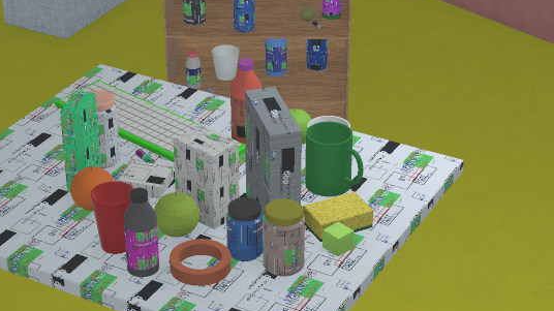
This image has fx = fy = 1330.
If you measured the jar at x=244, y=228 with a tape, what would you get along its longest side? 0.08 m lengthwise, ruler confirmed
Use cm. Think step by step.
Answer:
True size ≈ 8.0 cm (as stated)
There's nothing to calculate: the length is 8.0 cm.
